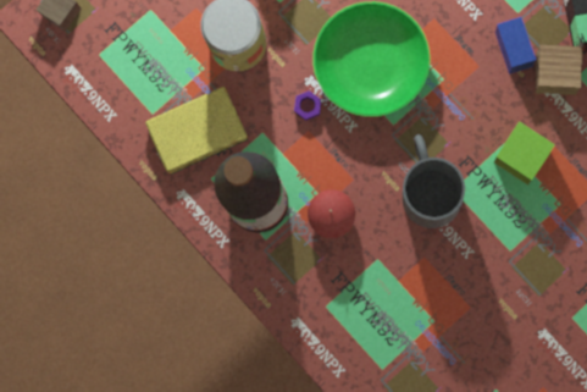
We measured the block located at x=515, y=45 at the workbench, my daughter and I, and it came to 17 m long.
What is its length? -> 17 m can't be right. It looks like about 0.07 m.
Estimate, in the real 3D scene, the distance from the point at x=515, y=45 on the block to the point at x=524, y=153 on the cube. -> ~0.14 m
